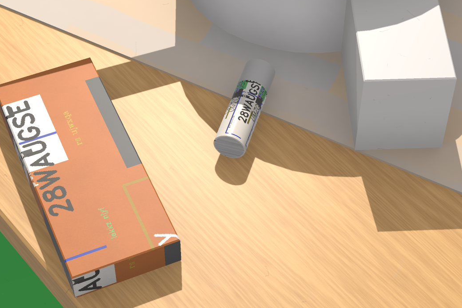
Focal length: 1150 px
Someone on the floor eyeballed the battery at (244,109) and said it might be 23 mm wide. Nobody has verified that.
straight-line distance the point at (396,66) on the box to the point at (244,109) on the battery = 102 mm
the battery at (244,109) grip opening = 20 mm
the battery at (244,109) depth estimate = 727 mm
